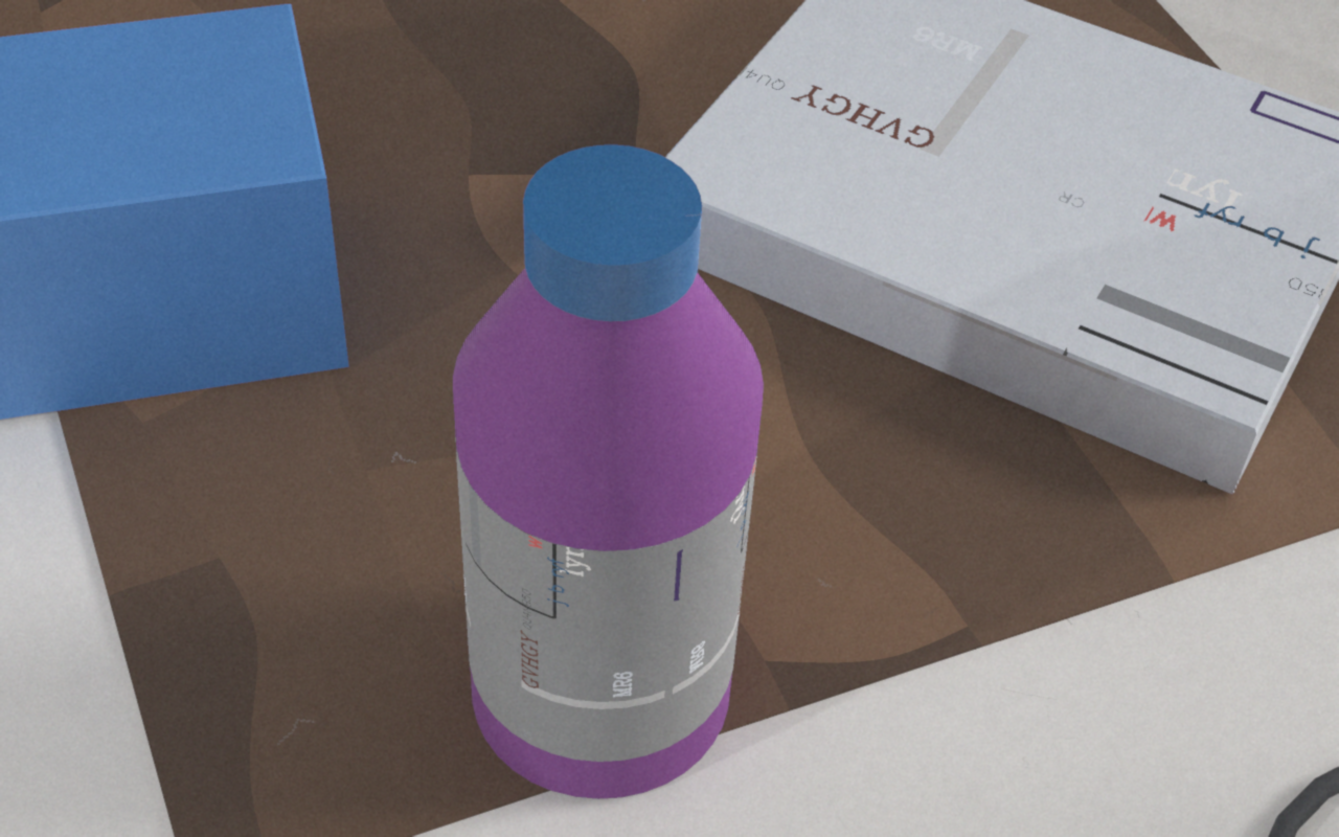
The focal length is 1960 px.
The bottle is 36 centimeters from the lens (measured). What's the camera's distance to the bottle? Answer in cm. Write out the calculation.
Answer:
Distance ≈ 36.0 cm (your figure)
So the depth is 36.0 cm.
